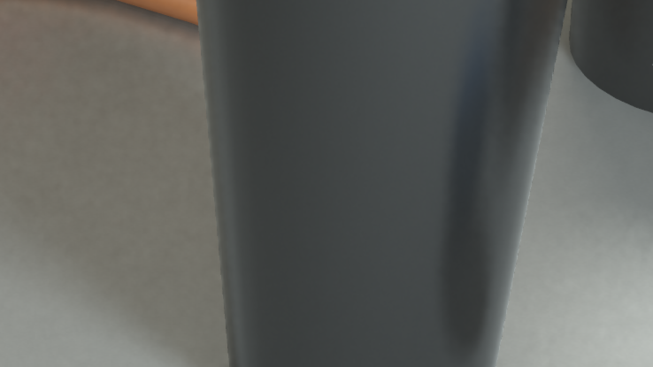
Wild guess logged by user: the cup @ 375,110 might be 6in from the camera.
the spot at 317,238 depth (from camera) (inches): 34
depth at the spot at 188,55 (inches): 39
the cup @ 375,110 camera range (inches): 33
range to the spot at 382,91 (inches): 33
